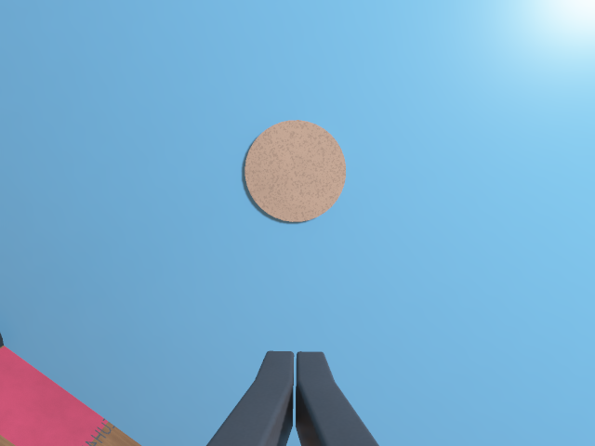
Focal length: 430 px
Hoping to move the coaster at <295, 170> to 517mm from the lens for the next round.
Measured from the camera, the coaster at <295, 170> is 423mm away.
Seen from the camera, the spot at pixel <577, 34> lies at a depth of 405mm.
